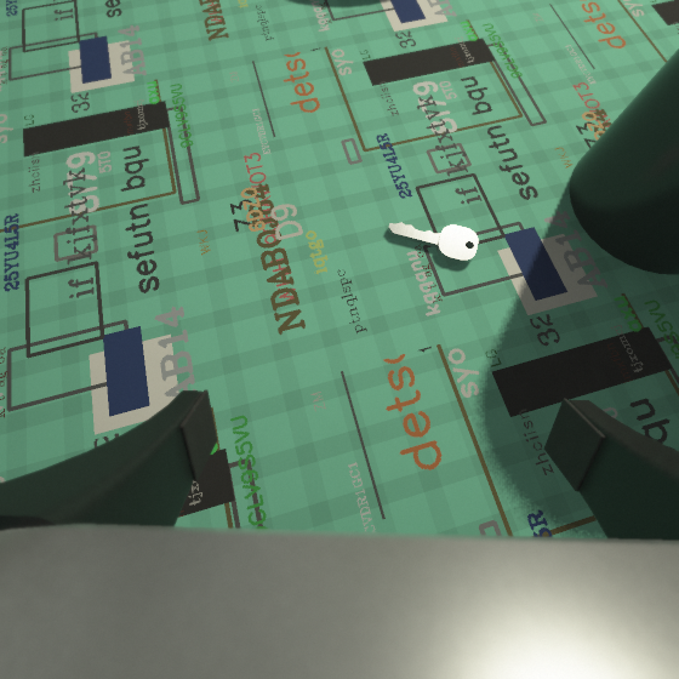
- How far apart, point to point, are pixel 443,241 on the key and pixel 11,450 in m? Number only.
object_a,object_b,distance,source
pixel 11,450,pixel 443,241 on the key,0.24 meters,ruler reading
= 0.24
